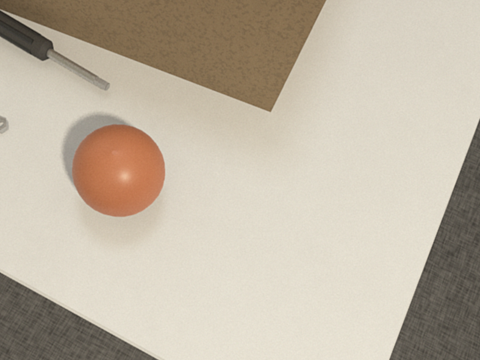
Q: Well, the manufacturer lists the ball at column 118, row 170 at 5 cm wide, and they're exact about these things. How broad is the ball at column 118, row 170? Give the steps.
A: Actual span = 5.0 cm (from the question)
There's nothing to calculate: the width is 5.0 cm.
